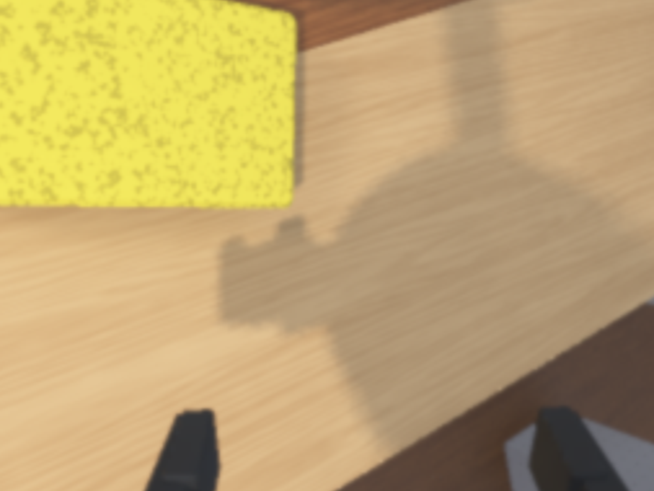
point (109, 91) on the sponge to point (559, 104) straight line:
25 centimeters
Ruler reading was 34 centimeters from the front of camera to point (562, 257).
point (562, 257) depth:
34 centimeters
